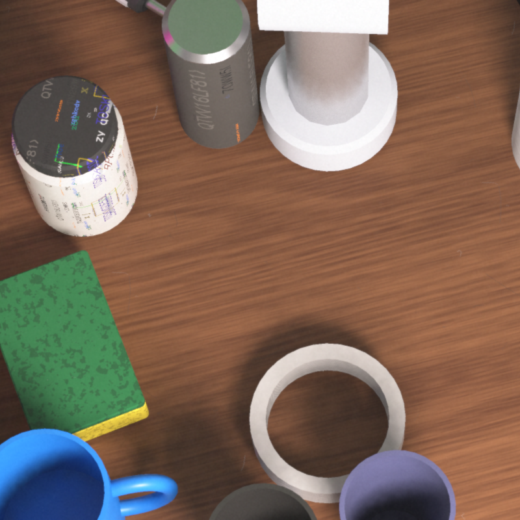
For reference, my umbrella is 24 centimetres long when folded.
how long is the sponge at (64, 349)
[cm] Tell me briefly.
I'd put the sponge at (64, 349) at 11.3 centimetres.

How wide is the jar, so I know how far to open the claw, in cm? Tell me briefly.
Looks like 6.6 centimetres.

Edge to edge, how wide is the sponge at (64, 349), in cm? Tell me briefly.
I'd put it at 7.1 centimetres.

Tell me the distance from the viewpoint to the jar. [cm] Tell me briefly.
The depth is 119.8 centimetres.

